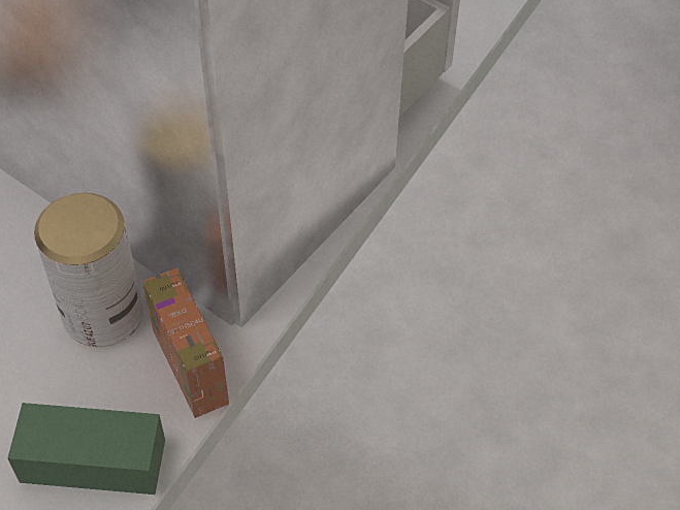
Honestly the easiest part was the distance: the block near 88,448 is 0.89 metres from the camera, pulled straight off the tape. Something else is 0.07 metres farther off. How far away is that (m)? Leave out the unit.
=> 0.96
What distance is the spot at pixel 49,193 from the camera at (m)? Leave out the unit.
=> 1.067
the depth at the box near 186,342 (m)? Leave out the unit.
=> 0.907
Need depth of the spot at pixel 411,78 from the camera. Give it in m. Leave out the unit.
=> 1.1
